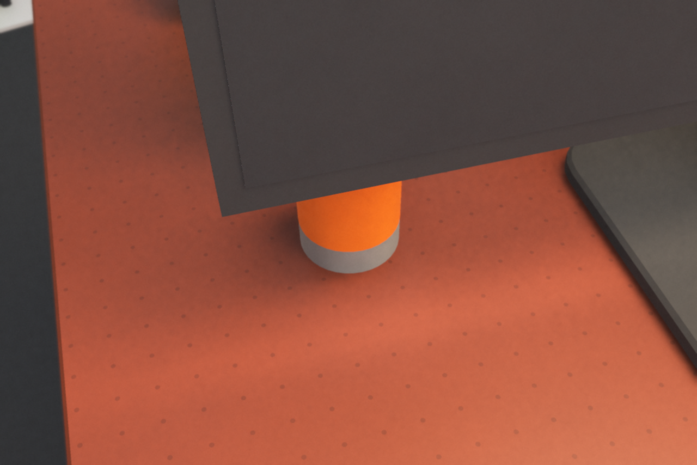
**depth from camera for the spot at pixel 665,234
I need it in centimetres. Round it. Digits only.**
35

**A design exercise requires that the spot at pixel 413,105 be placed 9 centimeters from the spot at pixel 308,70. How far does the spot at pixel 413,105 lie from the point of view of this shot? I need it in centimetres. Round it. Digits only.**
23

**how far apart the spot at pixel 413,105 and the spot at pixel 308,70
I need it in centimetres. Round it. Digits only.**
4

